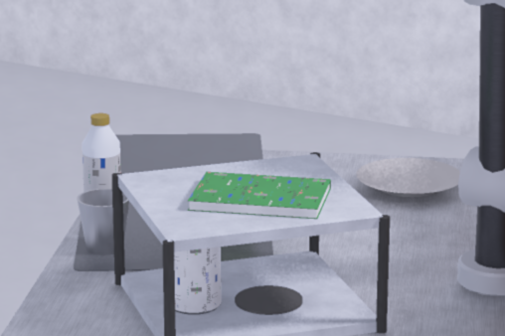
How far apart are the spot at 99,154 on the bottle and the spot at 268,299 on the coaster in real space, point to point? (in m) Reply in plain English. approx 0.49 m
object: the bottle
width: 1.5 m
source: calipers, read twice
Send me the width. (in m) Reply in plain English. About 0.06 m, going by the photo. Is 1.5 m a typo?
